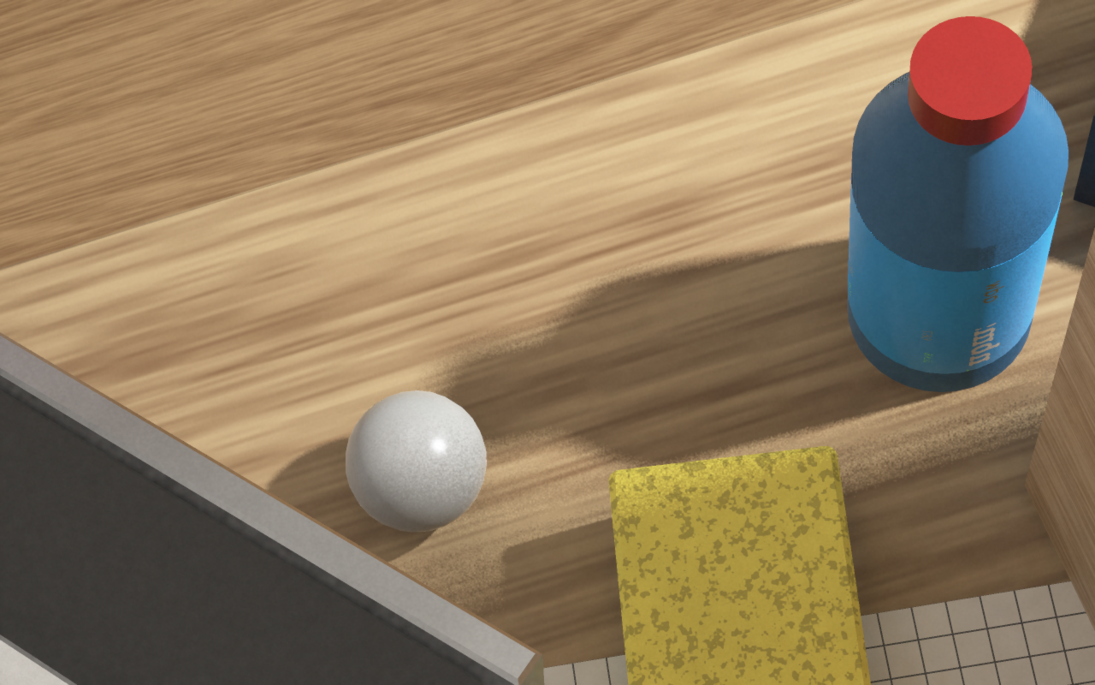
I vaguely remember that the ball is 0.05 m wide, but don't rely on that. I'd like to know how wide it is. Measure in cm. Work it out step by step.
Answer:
Depth: about 61.3 cm
Opposite edges: (346, 461), (486, 461)
Span in pixels = 486 - 346 = 140 px
Focal length: about 2050 px
True span = depth * span in pixels / focal length = 61.3 * 140 / 2050 = 4.2 cm
